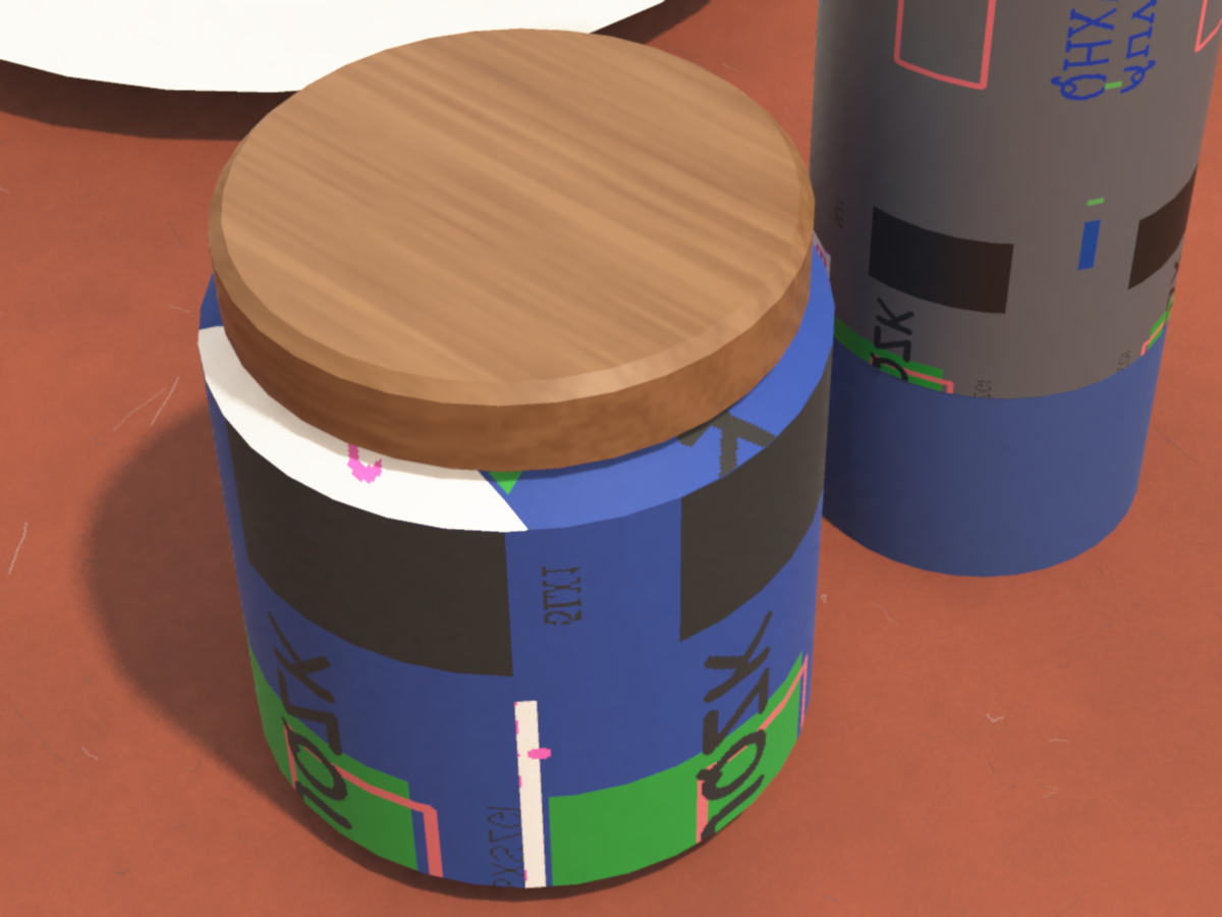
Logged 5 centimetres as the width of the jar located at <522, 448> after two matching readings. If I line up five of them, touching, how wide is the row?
25 centimetres
